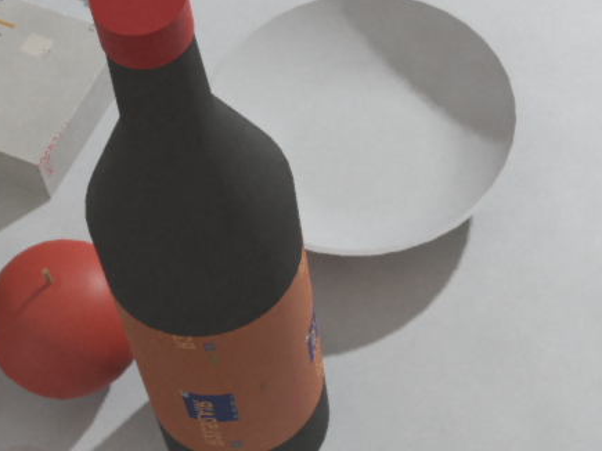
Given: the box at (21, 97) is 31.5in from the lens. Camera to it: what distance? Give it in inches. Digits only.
31.5
